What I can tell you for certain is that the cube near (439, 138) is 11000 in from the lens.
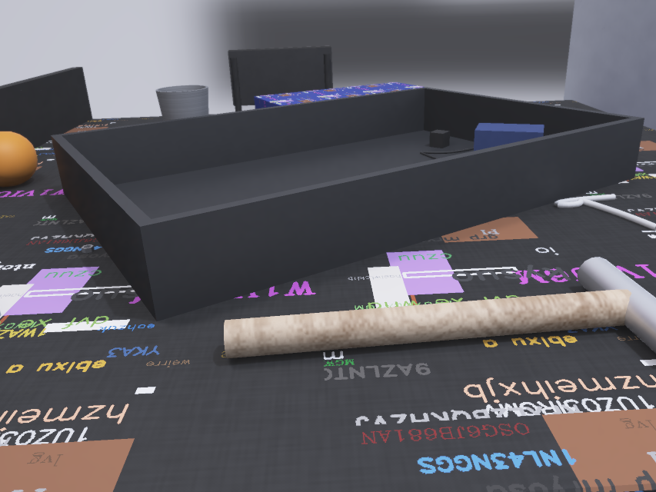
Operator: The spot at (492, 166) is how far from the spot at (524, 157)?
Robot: about 1.8 in
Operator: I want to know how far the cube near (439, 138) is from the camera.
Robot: I think there's been a mix-up: it looks like 34.8 in, not 11000 in.
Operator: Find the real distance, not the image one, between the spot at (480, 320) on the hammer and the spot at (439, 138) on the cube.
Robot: about 21.9 in
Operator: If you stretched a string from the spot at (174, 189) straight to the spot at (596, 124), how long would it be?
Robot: about 21.4 in
